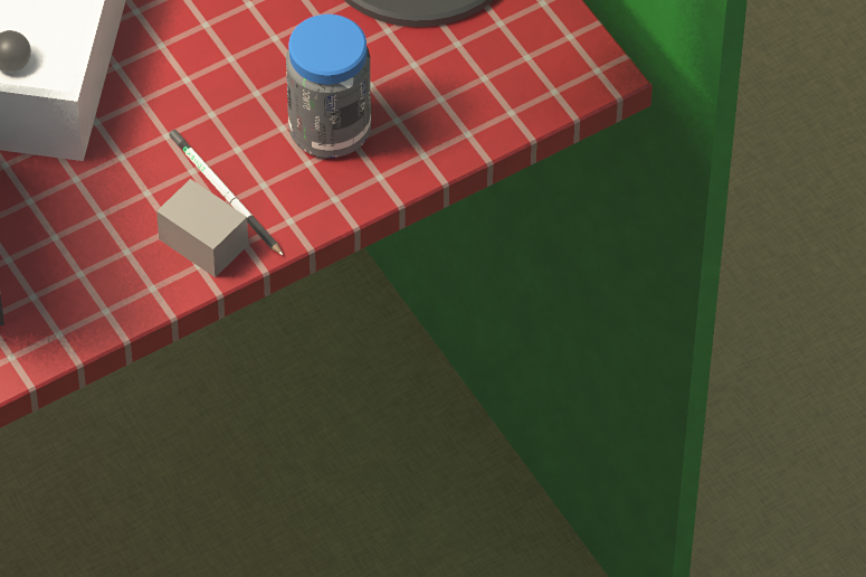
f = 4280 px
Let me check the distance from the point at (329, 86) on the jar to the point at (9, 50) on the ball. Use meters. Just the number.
0.27

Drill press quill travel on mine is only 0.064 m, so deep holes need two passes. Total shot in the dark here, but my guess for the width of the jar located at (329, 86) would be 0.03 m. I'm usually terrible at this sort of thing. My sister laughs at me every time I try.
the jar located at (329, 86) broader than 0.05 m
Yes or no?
yes

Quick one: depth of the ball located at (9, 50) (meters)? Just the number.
3.29

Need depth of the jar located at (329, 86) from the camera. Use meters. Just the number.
3.21

